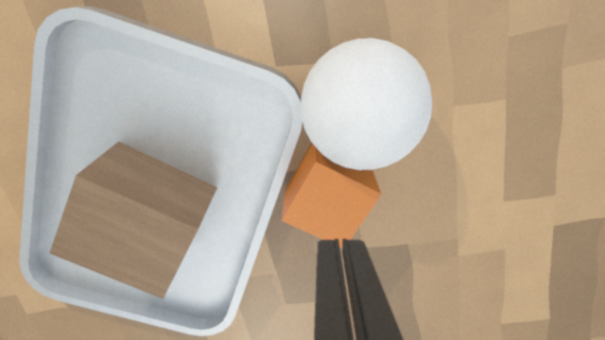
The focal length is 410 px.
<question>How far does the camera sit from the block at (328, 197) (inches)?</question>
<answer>8.8</answer>
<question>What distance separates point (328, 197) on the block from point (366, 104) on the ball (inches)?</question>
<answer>2.6</answer>
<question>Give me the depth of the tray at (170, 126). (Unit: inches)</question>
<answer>9.8</answer>
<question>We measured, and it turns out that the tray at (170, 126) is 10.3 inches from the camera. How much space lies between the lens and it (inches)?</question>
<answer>10.3</answer>
